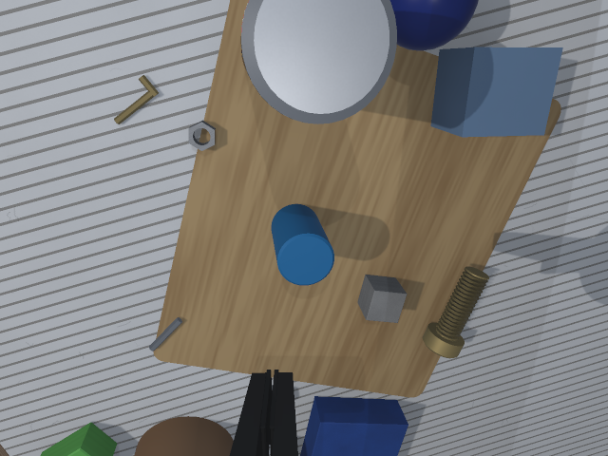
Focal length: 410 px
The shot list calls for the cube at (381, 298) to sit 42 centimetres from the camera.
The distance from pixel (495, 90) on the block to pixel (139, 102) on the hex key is 21.3 centimetres.
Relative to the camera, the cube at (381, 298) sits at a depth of 30.6 centimetres.
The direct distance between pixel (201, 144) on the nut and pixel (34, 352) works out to 20.8 centimetres.
